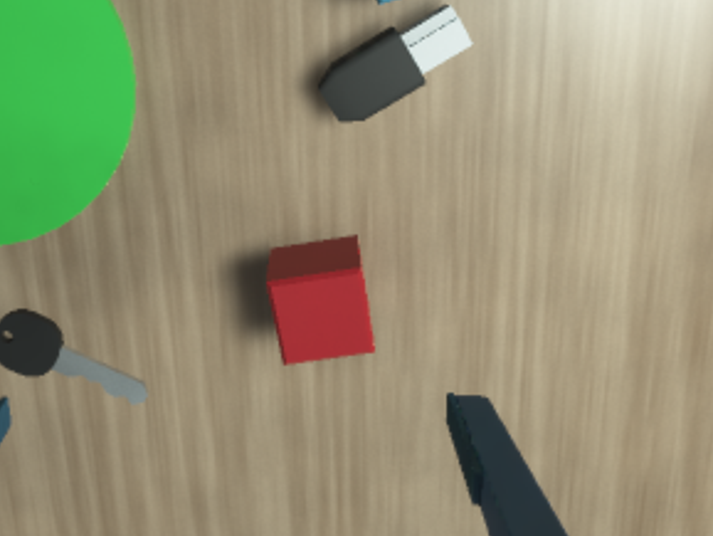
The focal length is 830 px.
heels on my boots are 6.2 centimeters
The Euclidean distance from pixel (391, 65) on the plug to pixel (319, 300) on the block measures 6.5 centimeters.
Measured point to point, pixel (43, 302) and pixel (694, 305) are 19.7 centimeters apart.
